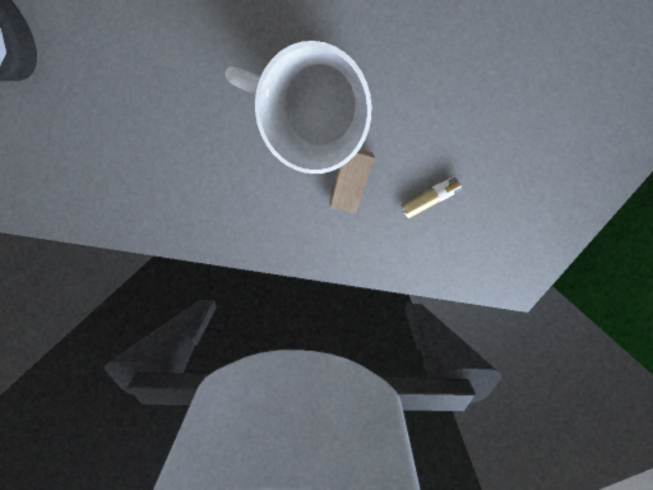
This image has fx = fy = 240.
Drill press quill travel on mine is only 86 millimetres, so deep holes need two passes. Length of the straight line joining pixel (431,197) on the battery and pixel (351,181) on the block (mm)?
103 millimetres.

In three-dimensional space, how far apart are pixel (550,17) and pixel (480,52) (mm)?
62 millimetres.

